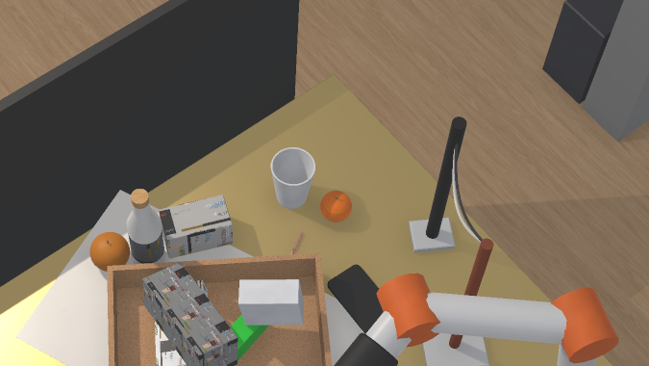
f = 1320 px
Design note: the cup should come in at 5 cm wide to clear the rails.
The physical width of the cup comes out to 7 cm.
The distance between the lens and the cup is 248 cm.
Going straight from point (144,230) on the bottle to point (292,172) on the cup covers 34 cm.
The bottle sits 228 cm from the camera.
